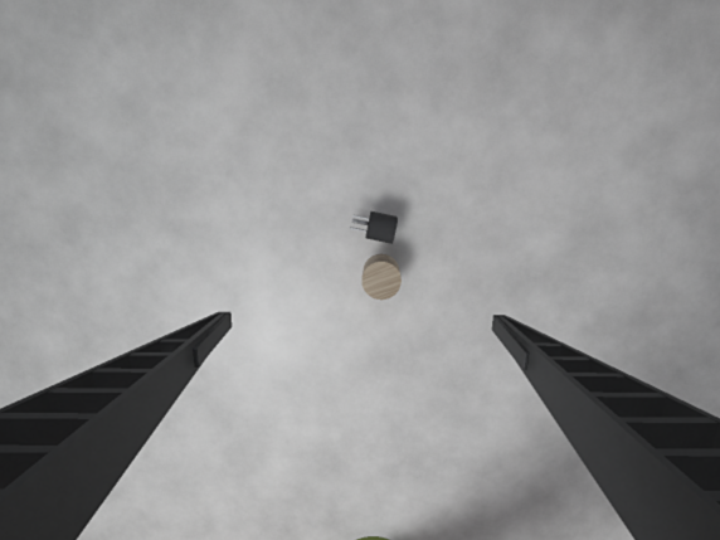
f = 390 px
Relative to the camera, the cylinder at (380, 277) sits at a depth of 38.9 cm.
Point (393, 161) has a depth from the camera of 39.6 cm.
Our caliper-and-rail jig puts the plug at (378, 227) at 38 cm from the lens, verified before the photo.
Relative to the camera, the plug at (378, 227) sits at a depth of 38 cm.
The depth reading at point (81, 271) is 44.6 cm.
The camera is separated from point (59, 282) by 45.1 cm.
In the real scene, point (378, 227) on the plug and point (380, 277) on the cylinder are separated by 5.2 cm, point to point.
